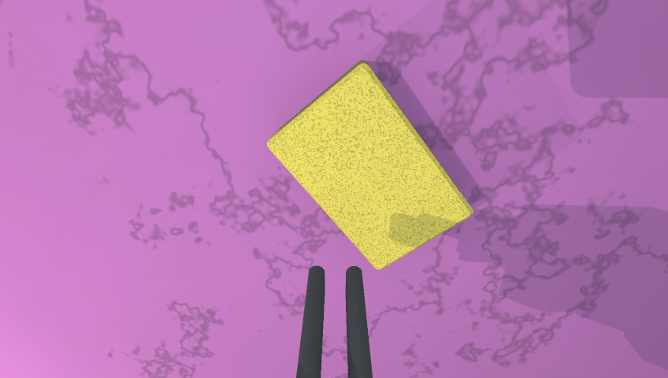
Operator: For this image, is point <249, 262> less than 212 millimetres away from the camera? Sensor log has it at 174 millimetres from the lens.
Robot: yes
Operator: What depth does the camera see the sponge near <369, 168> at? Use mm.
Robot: approx. 129 millimetres
